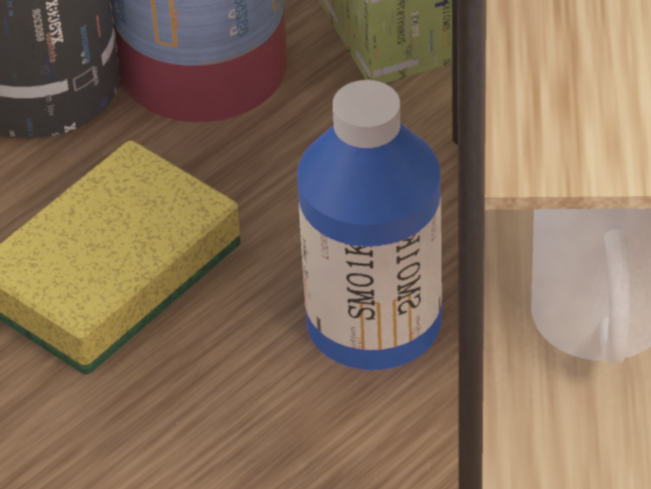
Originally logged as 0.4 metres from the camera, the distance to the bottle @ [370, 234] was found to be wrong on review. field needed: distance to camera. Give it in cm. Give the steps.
Actual span ≈ 6.4 cm
Endpoints: (301, 226), (441, 223)
Apparent span = √((441 − 301)² + (226 − 223)²) = 140 px
Focal length ≈ 2840 px
Depth = focal length × actual span ÷ apparent span = 2840 × 6.4 ÷ 140 = 129.8 cm
